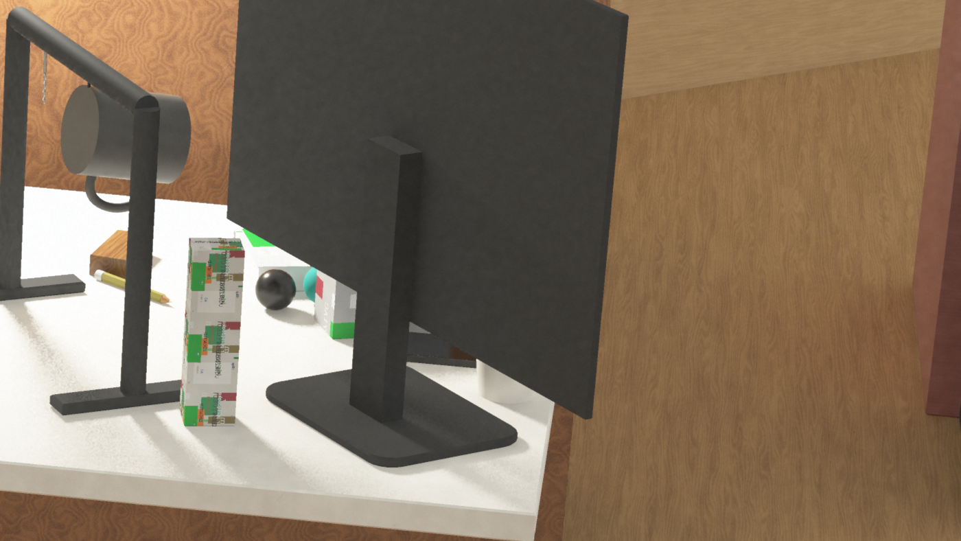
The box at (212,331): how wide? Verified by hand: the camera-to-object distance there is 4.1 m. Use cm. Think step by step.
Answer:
Distance from the camera = 410.0 cm (given)
Endpoints: (184, 330), (240, 333)
Size in pixels = sqrt((240 - 184)**2 + (333 - 330)**2) = 56 px
Focal length ~ 3920 px
True size = distance from the camera * size in pixels / focal length = 410.0 * 56 / 3920 = 5.9 cm
